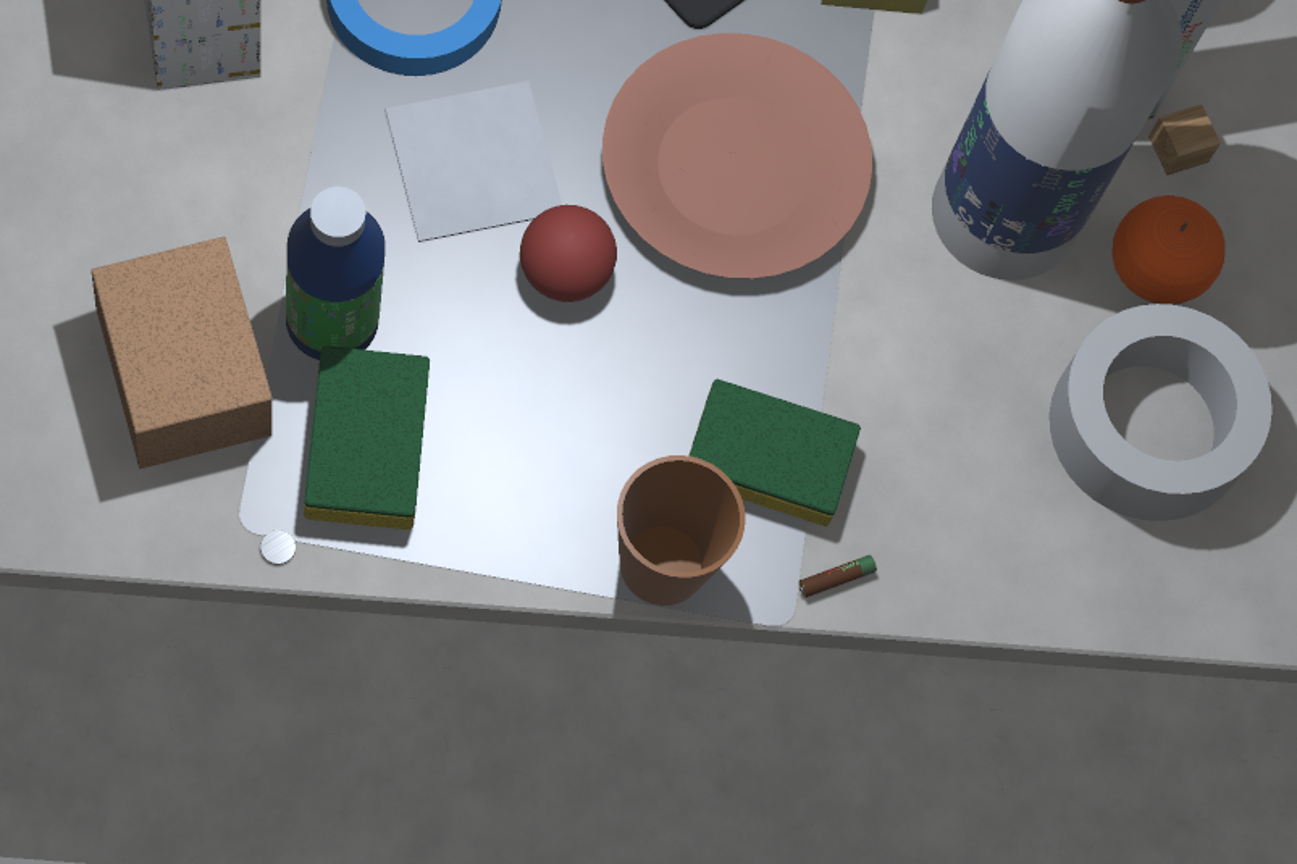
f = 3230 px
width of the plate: 16 cm.
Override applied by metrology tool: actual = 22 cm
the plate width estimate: 22 cm.
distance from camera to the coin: 254 cm.
